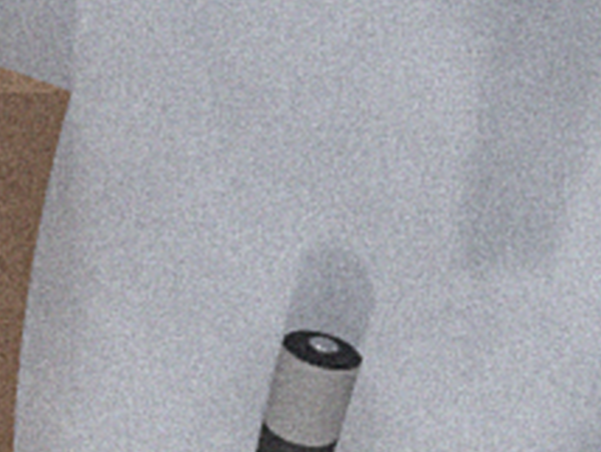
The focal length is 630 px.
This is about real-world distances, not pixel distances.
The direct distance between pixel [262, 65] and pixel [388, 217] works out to 4.4 cm.
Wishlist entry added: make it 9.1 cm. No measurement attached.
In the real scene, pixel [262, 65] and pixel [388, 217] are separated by 4.4 cm, point to point.
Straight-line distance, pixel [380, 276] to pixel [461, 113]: 4 cm.
